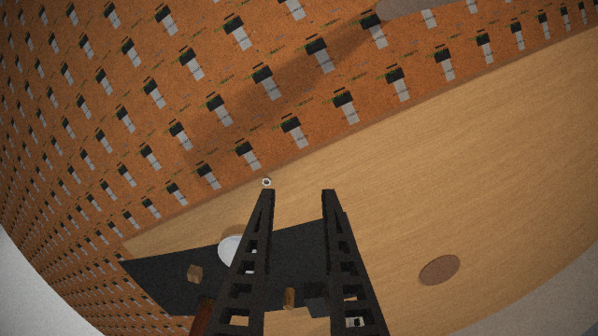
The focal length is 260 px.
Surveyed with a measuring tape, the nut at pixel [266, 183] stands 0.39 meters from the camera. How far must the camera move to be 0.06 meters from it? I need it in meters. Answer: 0.33
